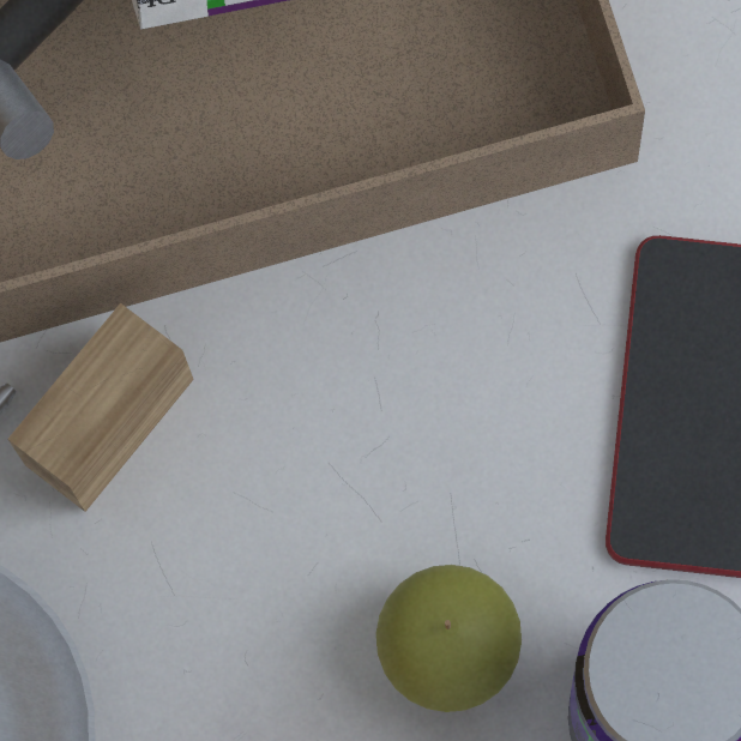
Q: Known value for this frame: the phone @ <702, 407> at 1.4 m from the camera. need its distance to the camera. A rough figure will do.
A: 1.4 m.
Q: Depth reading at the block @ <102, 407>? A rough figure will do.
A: 1.4 m from the camera.
